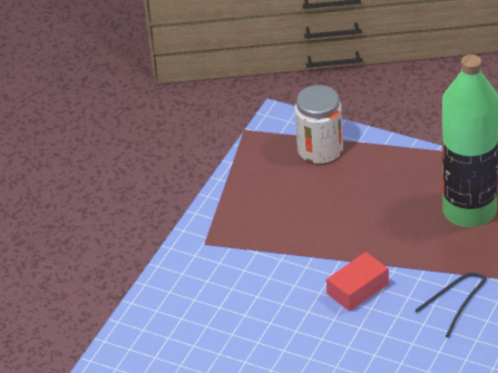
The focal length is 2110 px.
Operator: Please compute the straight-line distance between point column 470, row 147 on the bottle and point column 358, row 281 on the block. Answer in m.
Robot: 0.27 m.
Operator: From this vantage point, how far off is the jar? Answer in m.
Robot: 3.46 m.
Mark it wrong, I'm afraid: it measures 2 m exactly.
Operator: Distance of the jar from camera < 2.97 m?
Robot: Yes.
